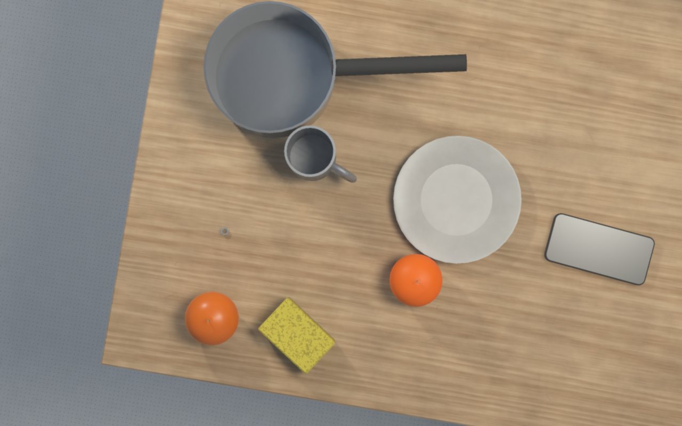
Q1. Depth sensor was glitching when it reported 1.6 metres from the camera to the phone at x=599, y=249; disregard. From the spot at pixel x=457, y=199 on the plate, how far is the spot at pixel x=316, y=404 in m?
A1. 1.04

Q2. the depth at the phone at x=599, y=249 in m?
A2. 1.49

